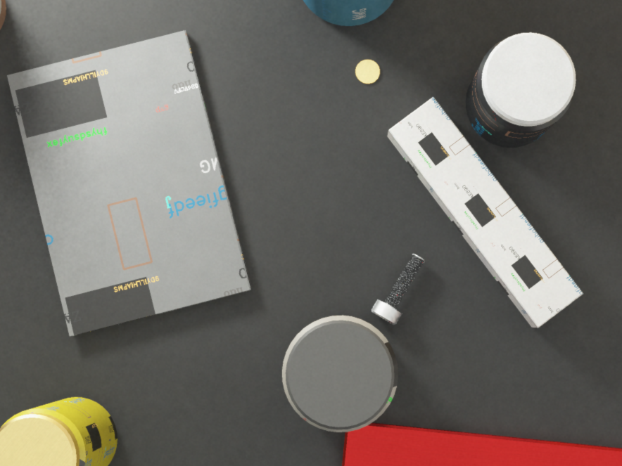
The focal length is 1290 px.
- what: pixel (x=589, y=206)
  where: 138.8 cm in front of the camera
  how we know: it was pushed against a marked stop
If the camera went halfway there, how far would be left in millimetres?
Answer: 694 millimetres
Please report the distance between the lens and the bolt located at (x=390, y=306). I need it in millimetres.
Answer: 1357 millimetres
